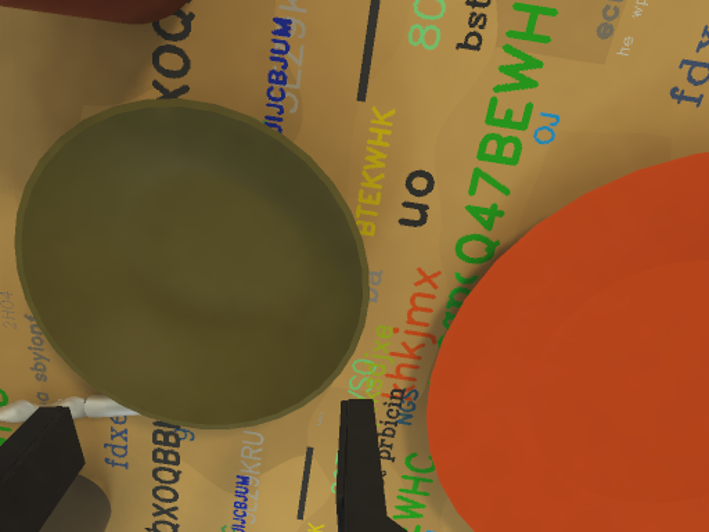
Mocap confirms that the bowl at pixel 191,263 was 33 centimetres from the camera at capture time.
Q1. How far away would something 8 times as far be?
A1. 264 centimetres

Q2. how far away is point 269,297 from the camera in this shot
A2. 33.6 centimetres

